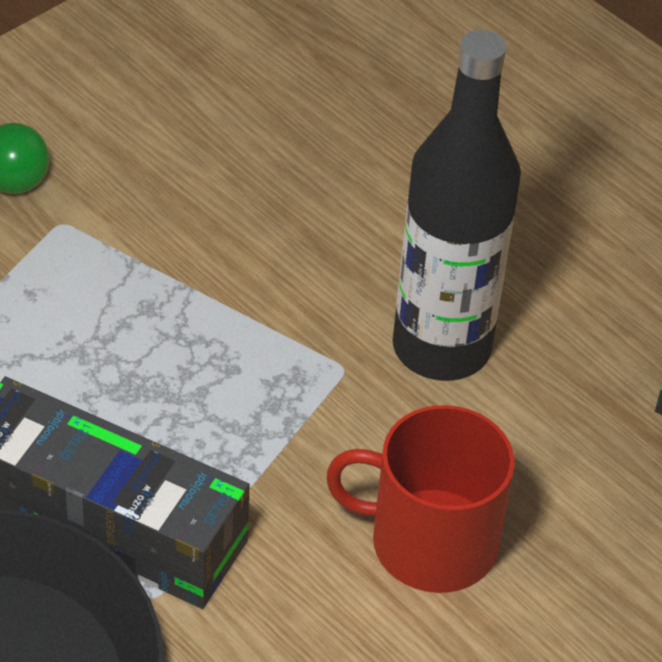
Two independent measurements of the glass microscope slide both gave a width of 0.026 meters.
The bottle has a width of 0.07 meters.
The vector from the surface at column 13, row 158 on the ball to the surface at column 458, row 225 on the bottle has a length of 0.39 meters.
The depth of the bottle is 1.51 meters.
